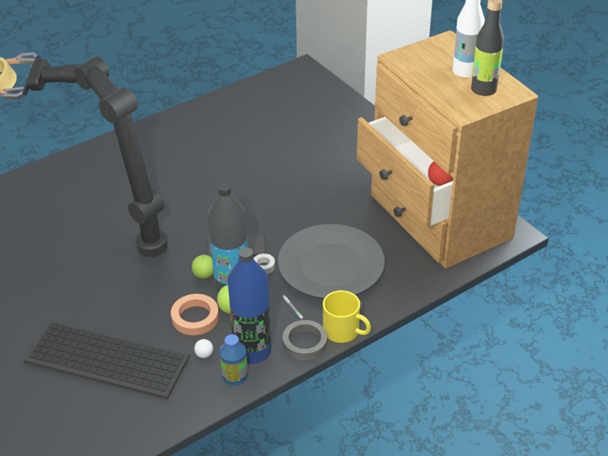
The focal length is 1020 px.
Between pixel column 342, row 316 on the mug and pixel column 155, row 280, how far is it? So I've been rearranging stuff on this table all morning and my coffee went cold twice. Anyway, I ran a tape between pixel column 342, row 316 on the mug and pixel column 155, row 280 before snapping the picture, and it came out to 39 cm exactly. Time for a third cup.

39 cm.

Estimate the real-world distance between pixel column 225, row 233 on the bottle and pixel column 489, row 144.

49 cm.

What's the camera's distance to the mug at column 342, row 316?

177 cm.

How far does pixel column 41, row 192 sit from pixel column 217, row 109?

45 cm.

